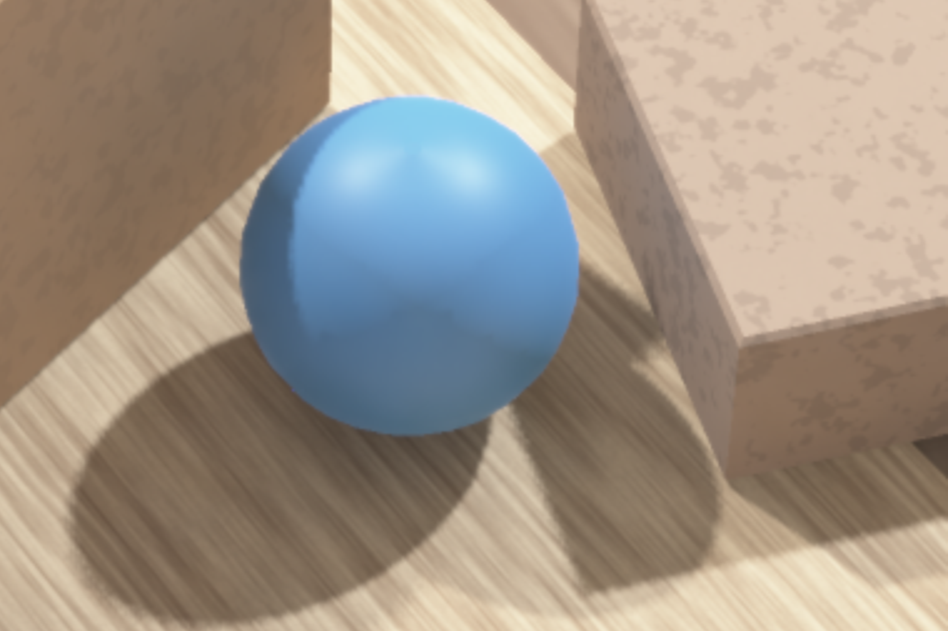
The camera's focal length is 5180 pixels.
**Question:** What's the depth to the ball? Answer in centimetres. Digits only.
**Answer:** 58.8

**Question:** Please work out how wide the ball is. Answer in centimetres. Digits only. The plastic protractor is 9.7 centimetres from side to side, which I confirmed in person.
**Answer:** 3.9

